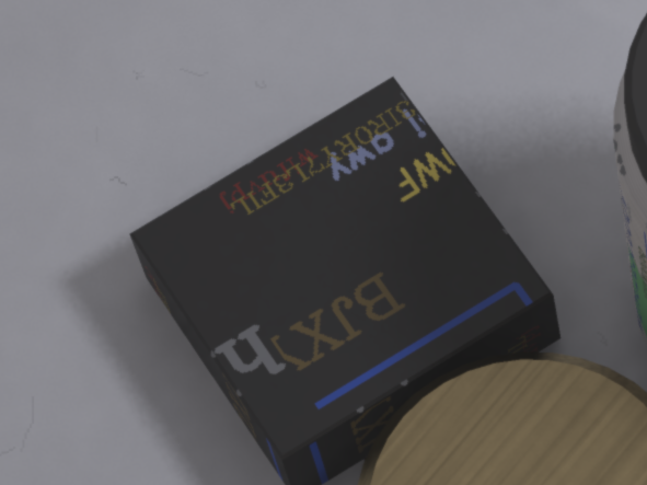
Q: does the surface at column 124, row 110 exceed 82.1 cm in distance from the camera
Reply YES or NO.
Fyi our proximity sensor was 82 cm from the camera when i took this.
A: YES
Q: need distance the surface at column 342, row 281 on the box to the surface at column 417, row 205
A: 2.8 cm
